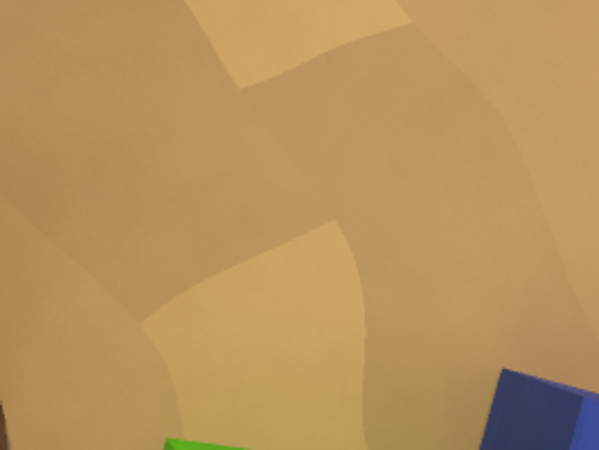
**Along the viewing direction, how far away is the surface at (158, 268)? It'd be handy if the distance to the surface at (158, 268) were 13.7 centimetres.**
~15.9 centimetres

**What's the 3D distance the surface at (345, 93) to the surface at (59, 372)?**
~6.6 centimetres

